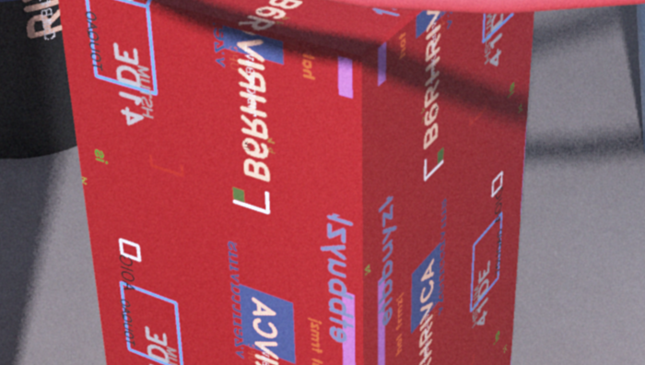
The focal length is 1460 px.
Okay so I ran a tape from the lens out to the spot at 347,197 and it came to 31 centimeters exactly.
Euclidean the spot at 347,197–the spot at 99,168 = 7 centimeters
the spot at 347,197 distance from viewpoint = 31 centimeters
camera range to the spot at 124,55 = 32.5 centimeters
